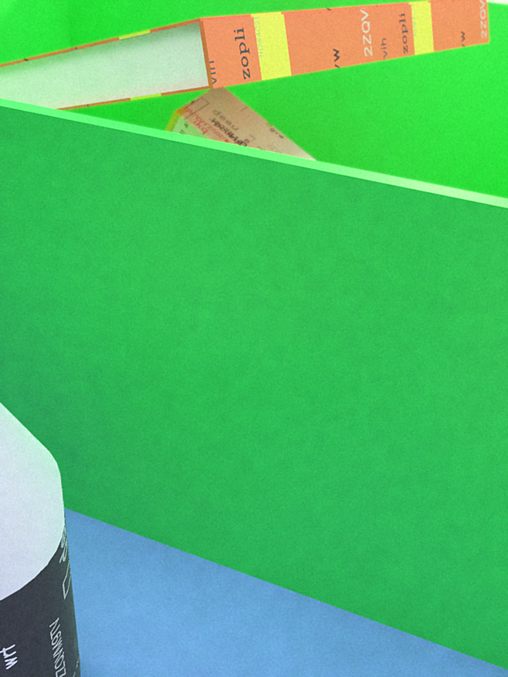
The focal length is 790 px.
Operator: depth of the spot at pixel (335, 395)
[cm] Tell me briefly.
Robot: Roughly 25 centimeters.
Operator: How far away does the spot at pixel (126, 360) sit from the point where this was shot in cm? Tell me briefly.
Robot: About 27.7 centimeters from the camera.
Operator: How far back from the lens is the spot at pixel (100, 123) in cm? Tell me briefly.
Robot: Around 23.5 centimeters.
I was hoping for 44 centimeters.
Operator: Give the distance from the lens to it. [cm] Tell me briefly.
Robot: Maybe 23.5 centimeters.
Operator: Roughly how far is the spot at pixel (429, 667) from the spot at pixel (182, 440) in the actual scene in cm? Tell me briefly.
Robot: They're about 11.9 centimeters apart.
